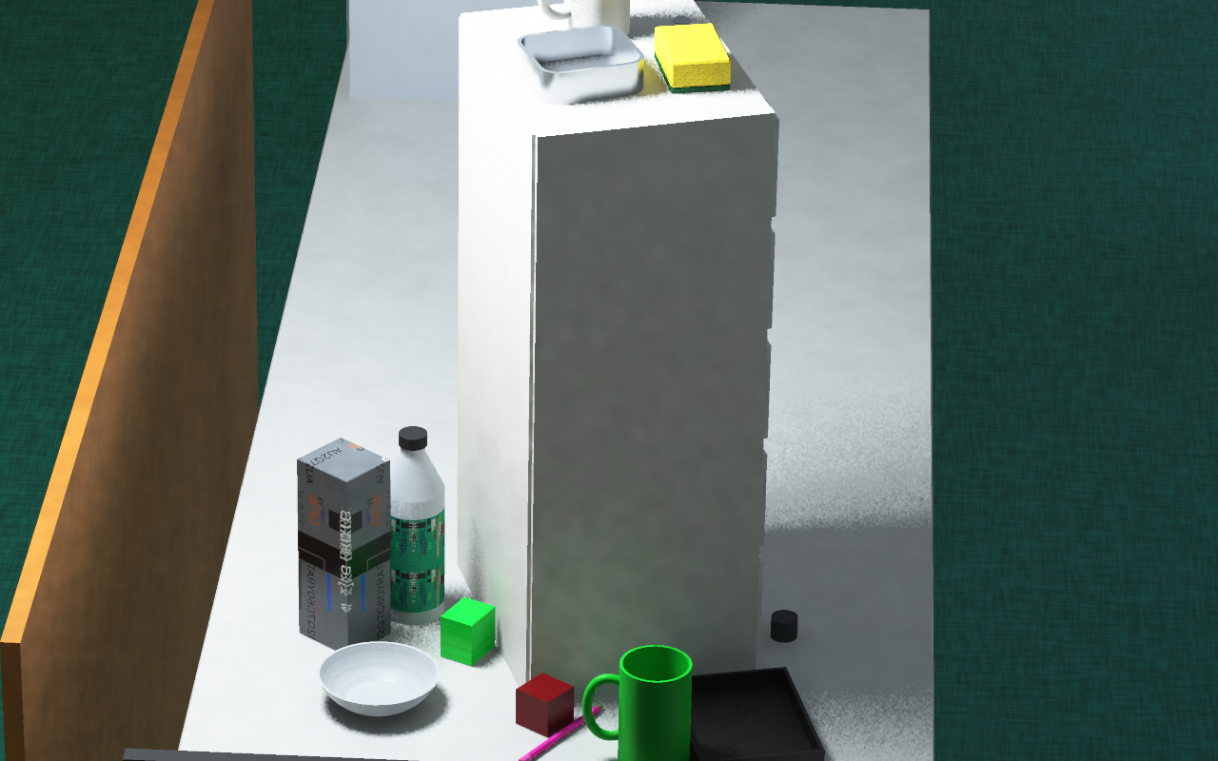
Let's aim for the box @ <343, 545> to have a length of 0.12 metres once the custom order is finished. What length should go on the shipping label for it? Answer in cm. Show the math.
Depth ≈ 533.0 cm
Edges: (343, 438), (345, 646)
Apparent size = sqrt((345 - 343)^2 + (646 - 438)^2) = 208 px
Focal length ≈ 5140 px
Physical size = depth * apparent size / focal length = 533.0 * 208 / 5140 = 21.6 cm
